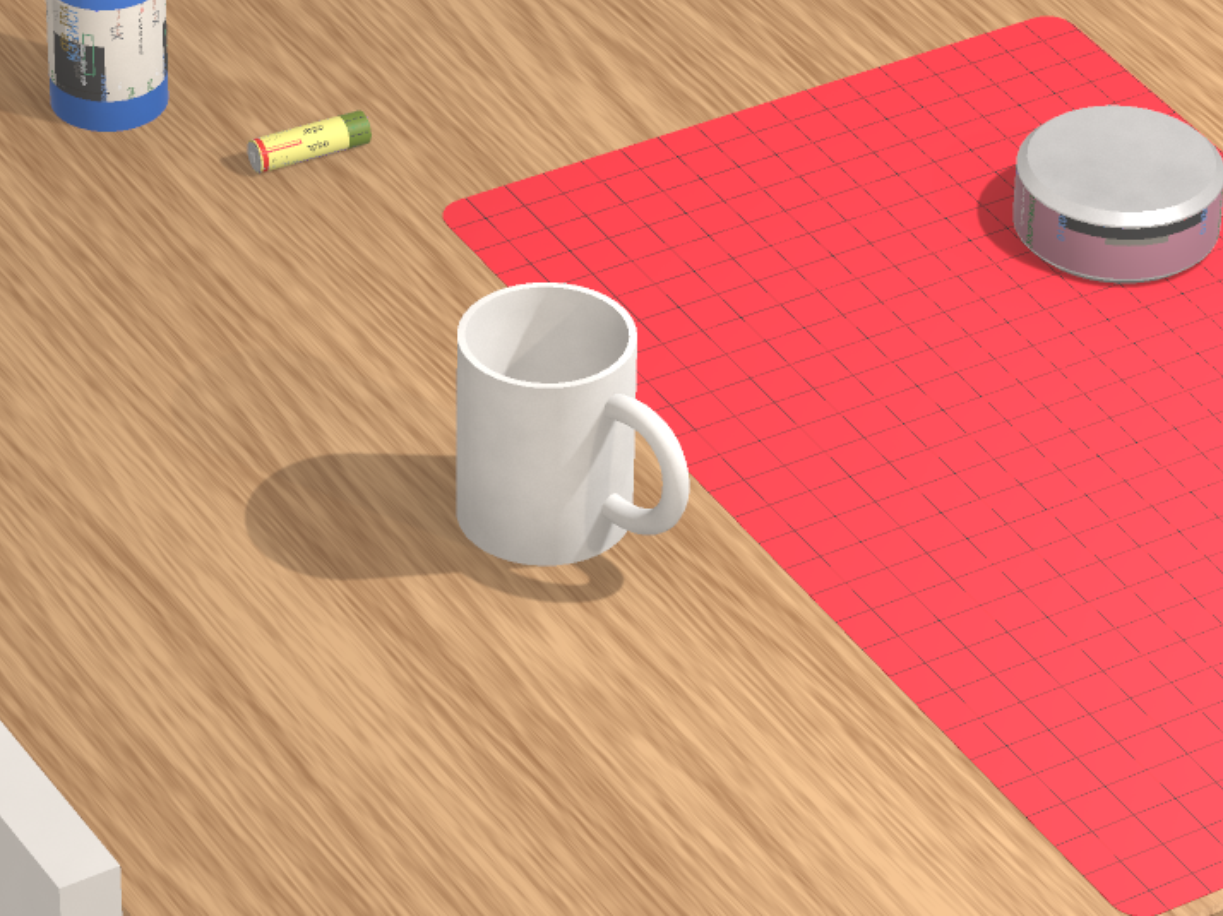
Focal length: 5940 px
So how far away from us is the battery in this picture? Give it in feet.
Measured from the camera, the battery is 8 feet away.

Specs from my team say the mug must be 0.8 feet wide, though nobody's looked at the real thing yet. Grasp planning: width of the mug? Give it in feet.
In reality, the mug is 0.3 feet wide.

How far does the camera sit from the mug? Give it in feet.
The depth of the mug is 7.2 feet.

